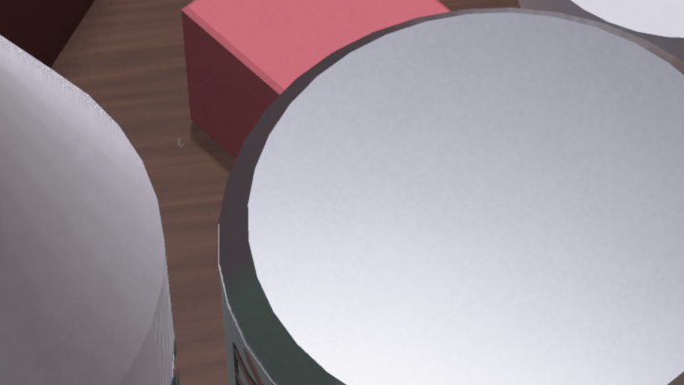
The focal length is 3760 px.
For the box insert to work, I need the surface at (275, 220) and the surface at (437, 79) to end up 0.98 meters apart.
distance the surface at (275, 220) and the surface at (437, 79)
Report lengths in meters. 0.031 meters
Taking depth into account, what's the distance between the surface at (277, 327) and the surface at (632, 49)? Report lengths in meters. 0.064 meters
